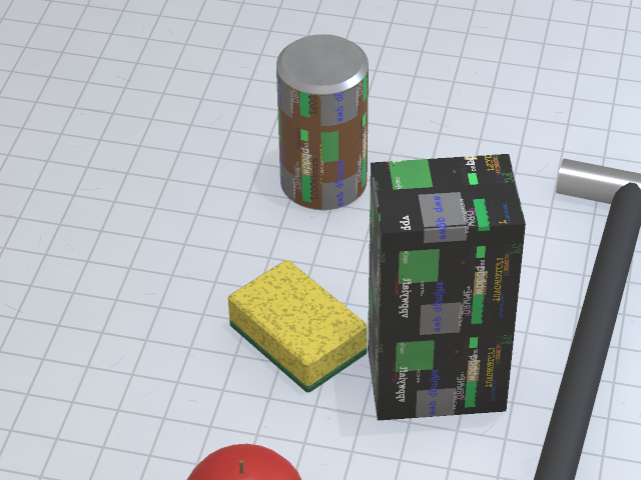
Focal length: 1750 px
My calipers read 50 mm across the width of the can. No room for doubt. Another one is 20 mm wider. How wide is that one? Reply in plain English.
That comes to 70 mm.
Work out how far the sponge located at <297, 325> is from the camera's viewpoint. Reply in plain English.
The camera is 933 mm from the sponge located at <297, 325>.
